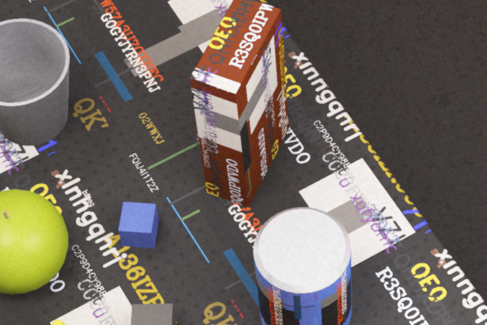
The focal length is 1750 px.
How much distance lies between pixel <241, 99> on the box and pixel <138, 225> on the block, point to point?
Roughly 16 centimetres
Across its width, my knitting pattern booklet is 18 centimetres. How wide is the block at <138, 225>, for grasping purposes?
Roughly 3 centimetres
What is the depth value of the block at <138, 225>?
Roughly 143 centimetres
